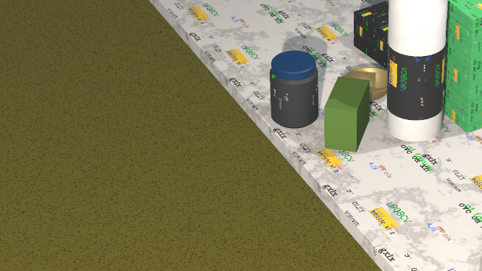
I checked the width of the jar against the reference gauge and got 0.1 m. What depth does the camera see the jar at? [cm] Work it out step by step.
True size = 10.0 cm (from the question)
Endpoints: (270, 89), (318, 89)
Size in the image = 318 - 270 = 48 px
Focal length ≈ 1420 px
Depth = focal length * true size / size in the image = 1420 * 10.0 / 48 = 295.8 cm
